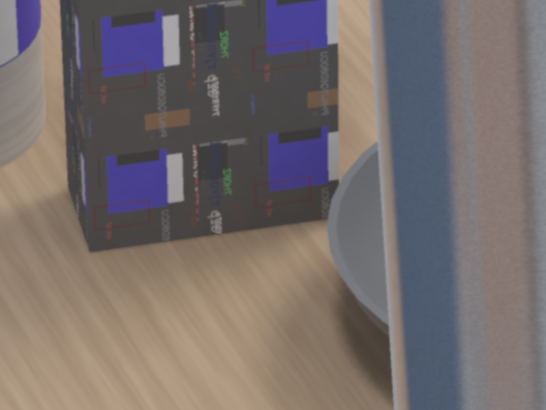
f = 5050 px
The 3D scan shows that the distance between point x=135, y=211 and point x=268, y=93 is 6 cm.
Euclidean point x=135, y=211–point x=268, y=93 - 6 cm.
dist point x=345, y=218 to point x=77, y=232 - 10 cm.
